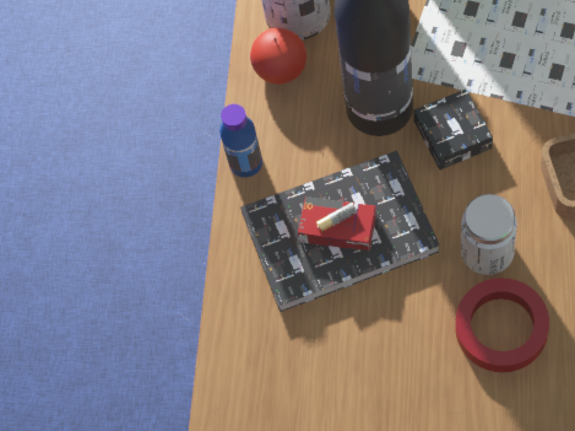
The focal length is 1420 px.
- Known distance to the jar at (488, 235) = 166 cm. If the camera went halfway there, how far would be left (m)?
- It works out to 0.83m.
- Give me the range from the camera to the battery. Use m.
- Depth: 1.72m.
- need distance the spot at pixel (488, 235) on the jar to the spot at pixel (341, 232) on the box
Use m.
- I get 0.19m.
